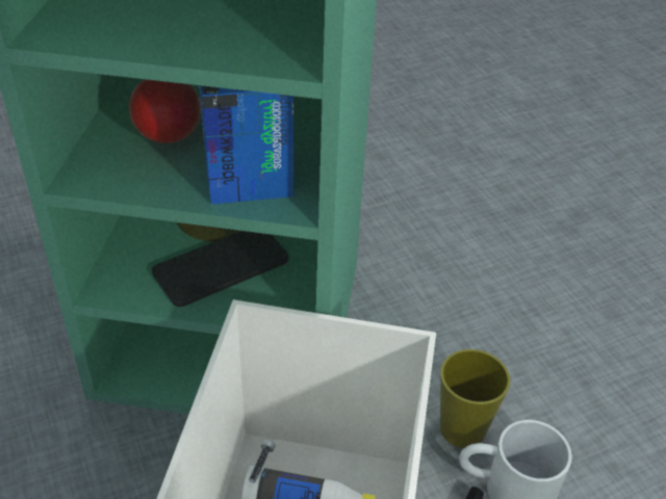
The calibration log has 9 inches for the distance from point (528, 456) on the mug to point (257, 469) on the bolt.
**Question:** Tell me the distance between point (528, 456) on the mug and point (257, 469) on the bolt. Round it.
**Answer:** 9 inches

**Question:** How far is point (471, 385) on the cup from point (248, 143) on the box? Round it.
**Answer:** 12 inches

